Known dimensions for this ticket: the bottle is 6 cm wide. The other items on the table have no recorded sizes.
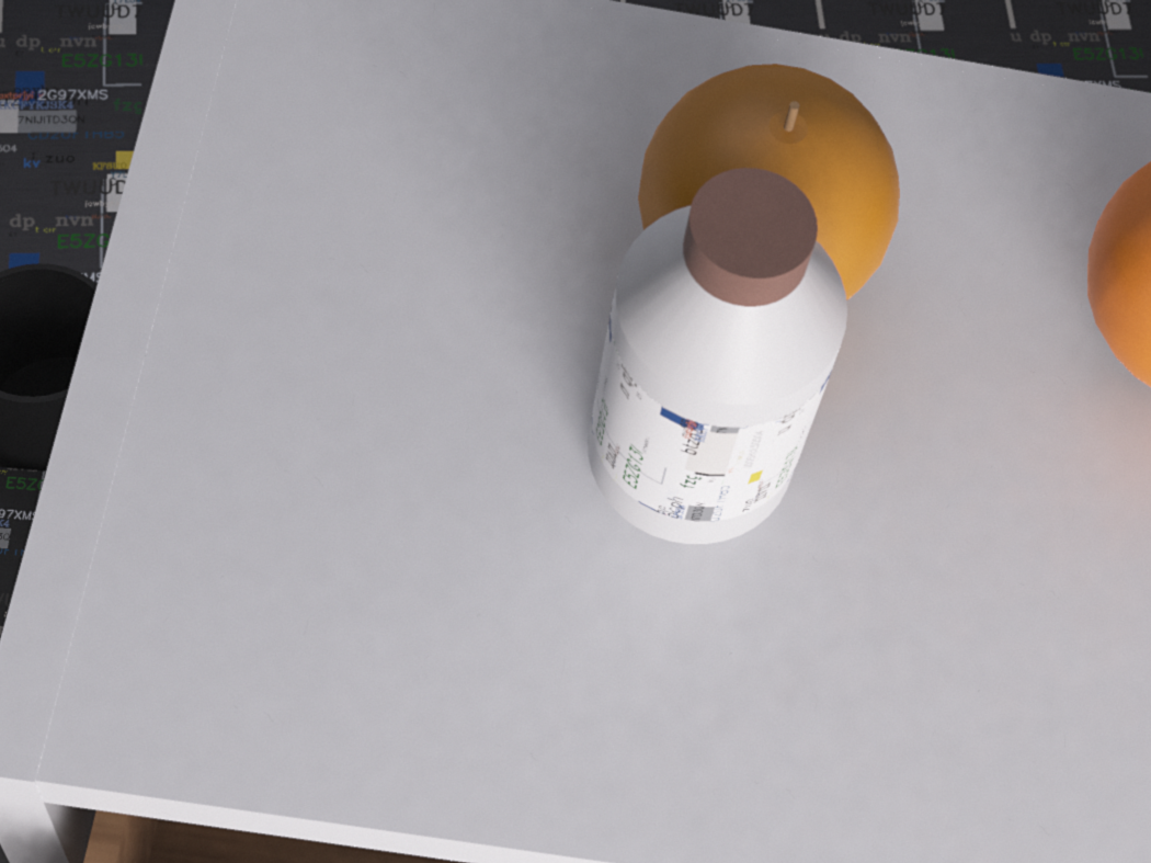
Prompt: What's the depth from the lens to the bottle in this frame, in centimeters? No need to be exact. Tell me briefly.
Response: 59 cm from the camera.

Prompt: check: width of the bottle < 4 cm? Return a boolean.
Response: False

